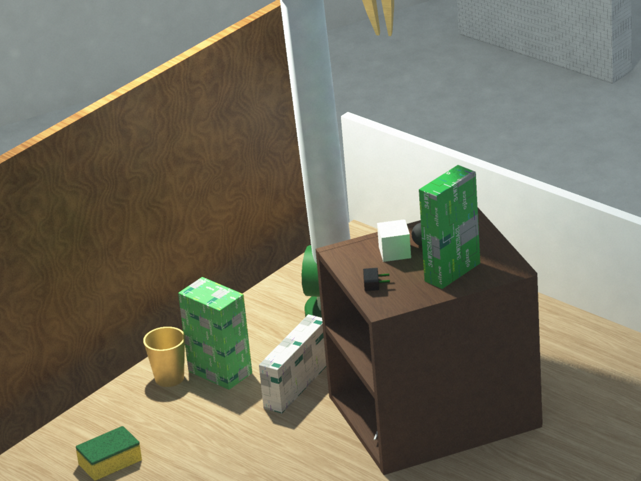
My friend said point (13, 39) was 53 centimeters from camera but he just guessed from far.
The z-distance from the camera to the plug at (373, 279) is 381 centimeters.
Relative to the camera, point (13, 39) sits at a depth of 667 centimeters.
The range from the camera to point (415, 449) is 390 centimeters.
